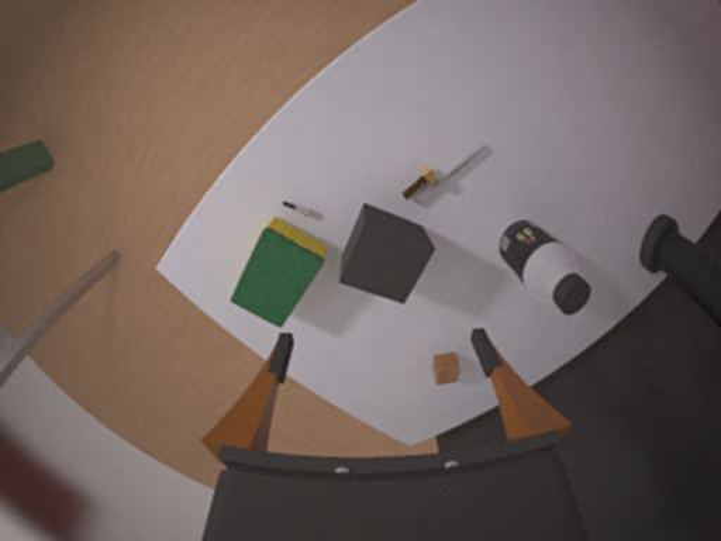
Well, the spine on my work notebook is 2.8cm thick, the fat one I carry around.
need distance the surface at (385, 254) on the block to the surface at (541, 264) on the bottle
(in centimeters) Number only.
12.4
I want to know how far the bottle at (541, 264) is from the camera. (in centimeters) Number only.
19.4
